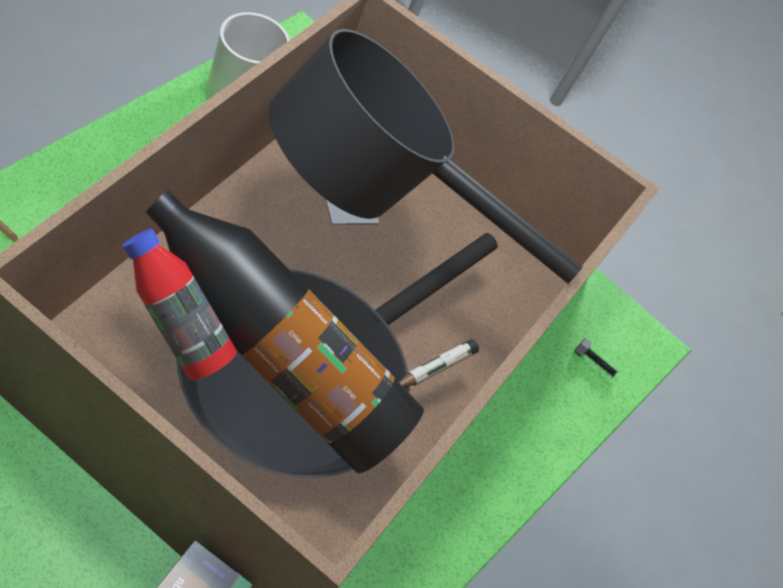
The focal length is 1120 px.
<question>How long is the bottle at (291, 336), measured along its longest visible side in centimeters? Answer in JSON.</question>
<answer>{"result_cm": 31.2}</answer>
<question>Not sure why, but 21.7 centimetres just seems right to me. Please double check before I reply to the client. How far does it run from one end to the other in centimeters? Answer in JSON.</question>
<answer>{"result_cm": 31.2}</answer>
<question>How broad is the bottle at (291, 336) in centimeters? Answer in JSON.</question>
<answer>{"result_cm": 8.5}</answer>
